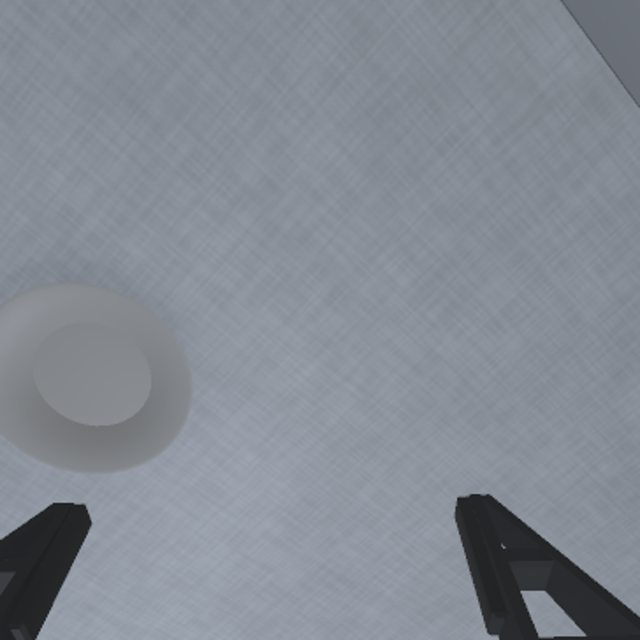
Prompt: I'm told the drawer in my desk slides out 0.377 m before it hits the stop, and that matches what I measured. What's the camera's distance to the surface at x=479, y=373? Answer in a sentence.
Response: The distance from the camera to the surface at x=479, y=373 is 0.358 m.

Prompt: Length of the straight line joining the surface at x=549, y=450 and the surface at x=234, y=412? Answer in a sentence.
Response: The vector from the surface at x=549, y=450 to the surface at x=234, y=412 has a length of 0.249 m.

